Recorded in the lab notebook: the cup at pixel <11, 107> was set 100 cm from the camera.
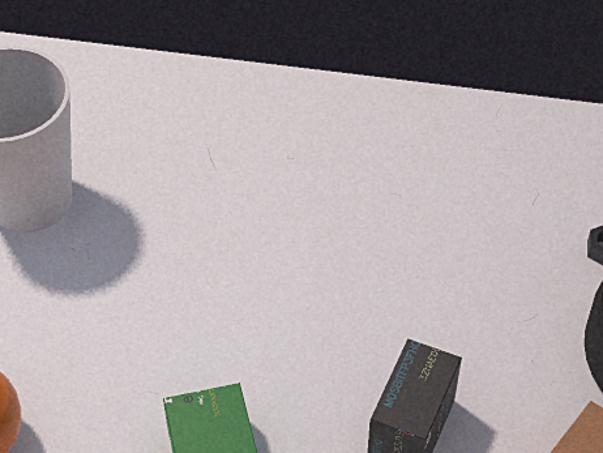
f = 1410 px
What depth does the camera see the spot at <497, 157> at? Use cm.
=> About 105.2 cm
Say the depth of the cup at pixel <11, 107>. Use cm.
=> 100 cm
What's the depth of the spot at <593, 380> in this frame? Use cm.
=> About 93 cm
